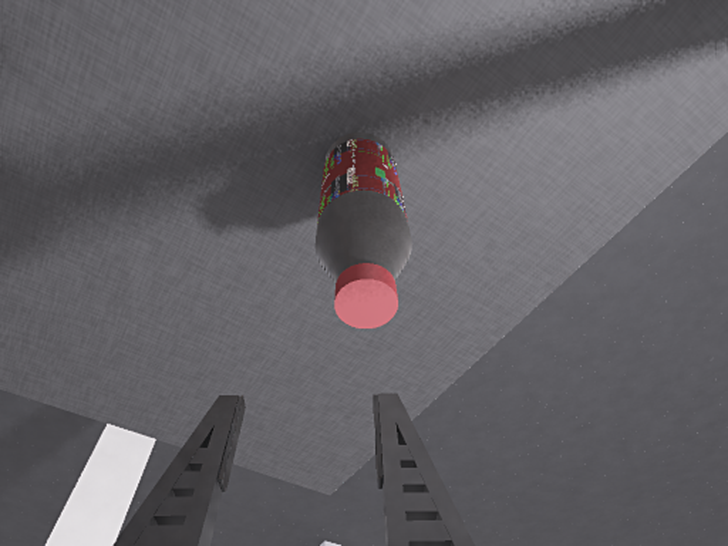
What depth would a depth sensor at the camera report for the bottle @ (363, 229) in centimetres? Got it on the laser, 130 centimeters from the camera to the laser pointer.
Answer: 23.5 centimeters.
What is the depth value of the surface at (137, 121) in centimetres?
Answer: 33.2 centimeters.
